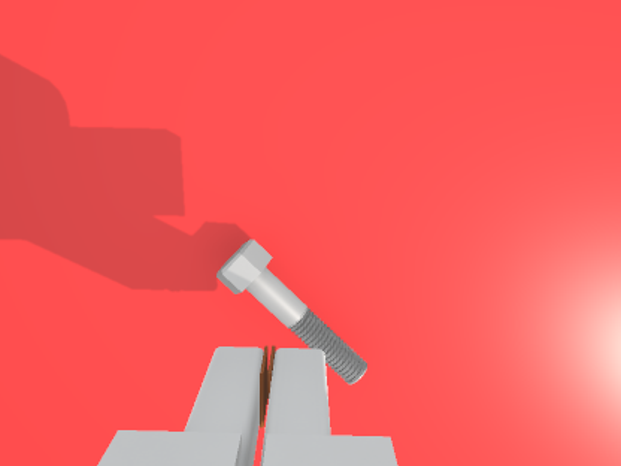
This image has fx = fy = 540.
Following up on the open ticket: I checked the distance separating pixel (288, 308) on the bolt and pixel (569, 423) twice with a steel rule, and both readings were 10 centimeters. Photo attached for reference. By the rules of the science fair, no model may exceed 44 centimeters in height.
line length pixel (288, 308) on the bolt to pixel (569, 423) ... 10 centimeters
